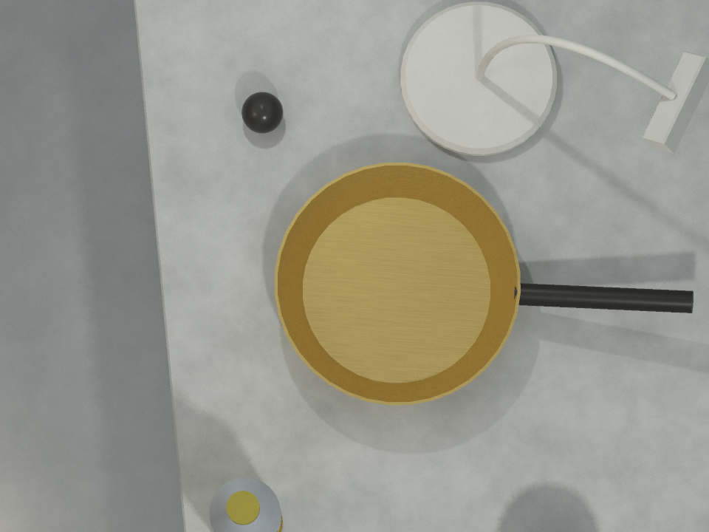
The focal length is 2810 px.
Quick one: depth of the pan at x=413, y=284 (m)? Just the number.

2.77

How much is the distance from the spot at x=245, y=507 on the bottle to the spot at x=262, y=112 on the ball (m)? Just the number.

0.43

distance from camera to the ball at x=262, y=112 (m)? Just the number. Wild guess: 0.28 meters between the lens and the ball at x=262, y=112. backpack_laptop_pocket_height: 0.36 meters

2.76

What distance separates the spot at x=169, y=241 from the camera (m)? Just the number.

2.78

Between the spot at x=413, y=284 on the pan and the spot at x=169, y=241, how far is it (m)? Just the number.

0.25

